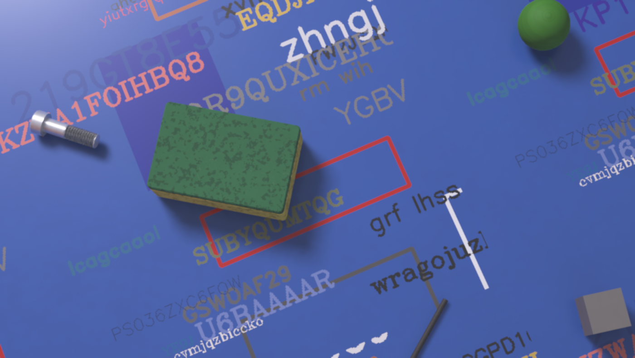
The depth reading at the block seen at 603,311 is 732 mm.
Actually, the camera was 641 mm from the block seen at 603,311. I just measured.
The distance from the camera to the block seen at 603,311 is 641 mm.
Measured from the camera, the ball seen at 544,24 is 670 mm away.
